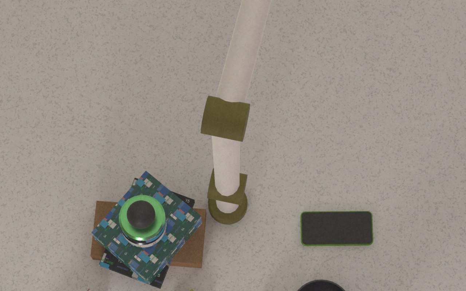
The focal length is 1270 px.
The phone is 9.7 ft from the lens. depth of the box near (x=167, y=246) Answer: The camera is 9.2 ft from the box near (x=167, y=246).
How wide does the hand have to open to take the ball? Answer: 0.2 ft
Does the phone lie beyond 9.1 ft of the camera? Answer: yes
